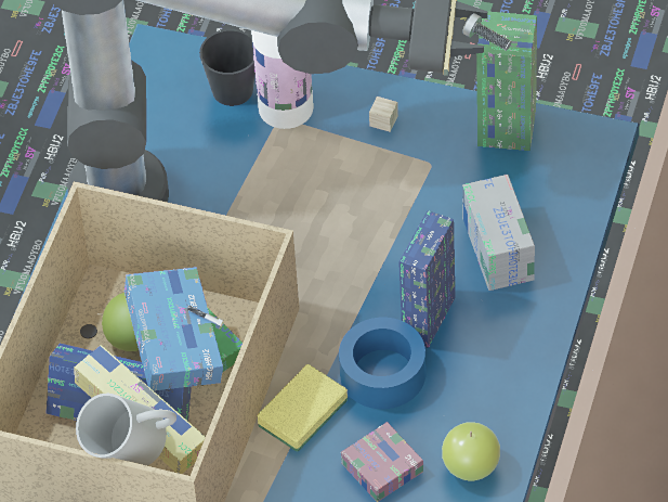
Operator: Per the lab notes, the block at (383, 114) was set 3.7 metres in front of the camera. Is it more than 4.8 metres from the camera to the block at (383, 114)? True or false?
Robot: False
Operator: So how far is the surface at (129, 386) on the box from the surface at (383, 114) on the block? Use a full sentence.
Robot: As the crow flies, the surface at (129, 386) on the box to the surface at (383, 114) on the block is 0.5 metres.
